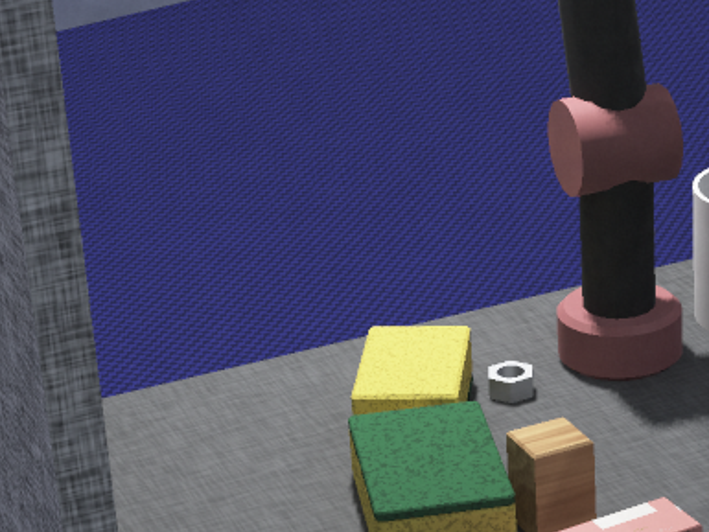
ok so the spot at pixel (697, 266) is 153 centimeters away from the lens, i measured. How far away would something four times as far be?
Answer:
612 centimeters
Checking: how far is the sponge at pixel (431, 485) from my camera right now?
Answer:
approximately 131 centimeters
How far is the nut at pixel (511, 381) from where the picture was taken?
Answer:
approximately 146 centimeters
